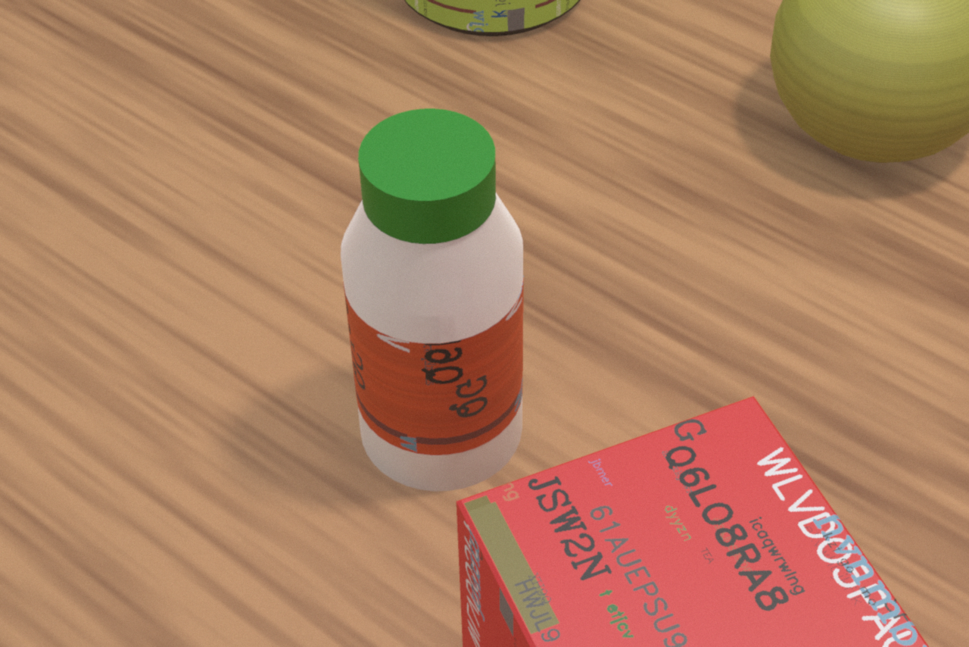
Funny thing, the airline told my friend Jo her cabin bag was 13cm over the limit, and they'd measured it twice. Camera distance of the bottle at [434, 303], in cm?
Roughly 36cm
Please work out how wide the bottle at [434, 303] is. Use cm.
Roughly 4.1cm
